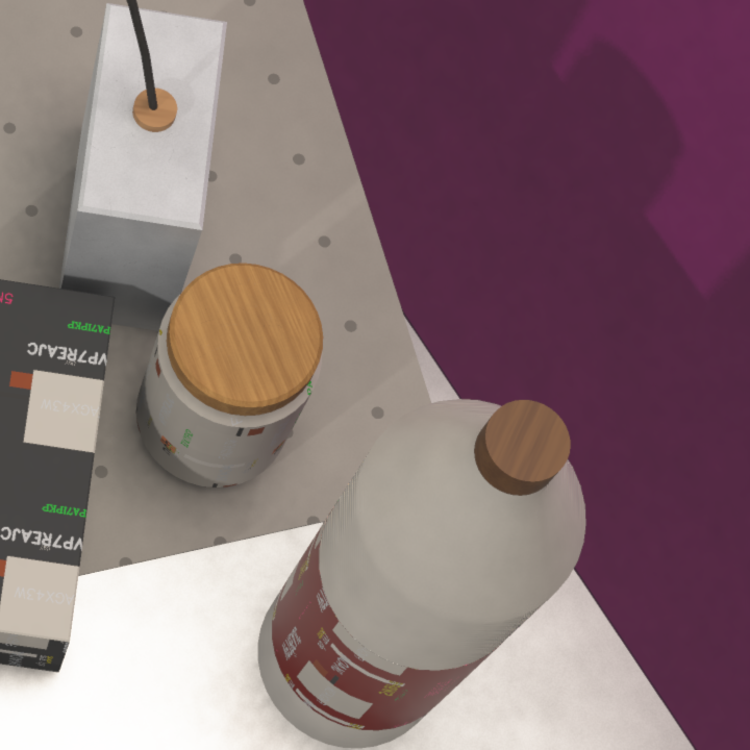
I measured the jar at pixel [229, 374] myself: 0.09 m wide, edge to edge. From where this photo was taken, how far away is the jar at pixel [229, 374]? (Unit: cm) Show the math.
True size ≈ 9.0 cm (from the question)
Opposite edges: (156, 339), (301, 411)
Size in the image = √((301 − 156)² + (411 − 339)²) = 162 px
Focal length ≈ 2320 px
Distance from the camera = focal length × true size ÷ size in the image = 2320 × 9.0 ÷ 162 = 128.9 cm
